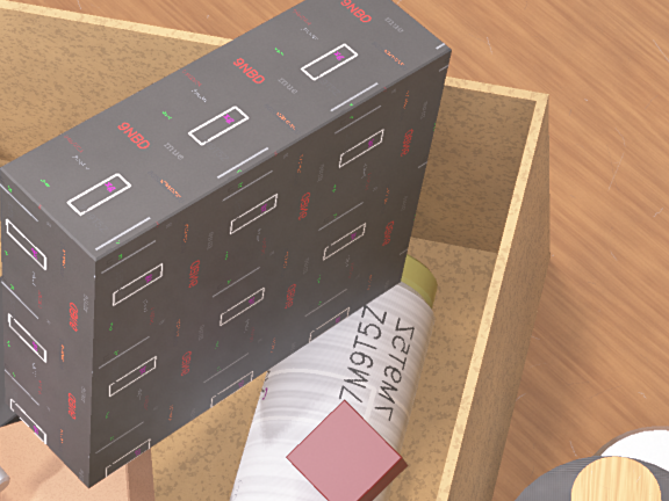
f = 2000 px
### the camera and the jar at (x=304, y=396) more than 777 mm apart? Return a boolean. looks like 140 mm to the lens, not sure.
True

